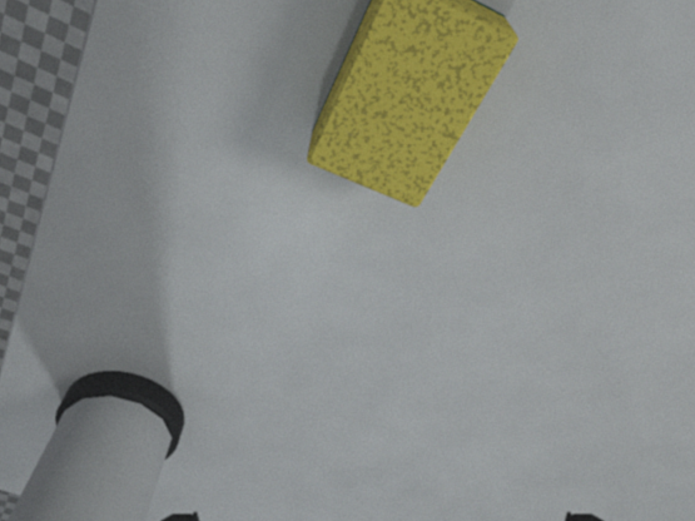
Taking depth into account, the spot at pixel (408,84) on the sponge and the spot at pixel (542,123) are 91 mm apart.
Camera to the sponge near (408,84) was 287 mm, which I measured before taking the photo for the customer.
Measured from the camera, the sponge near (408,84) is 287 mm away.
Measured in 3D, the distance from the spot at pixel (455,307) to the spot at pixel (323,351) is 98 mm.
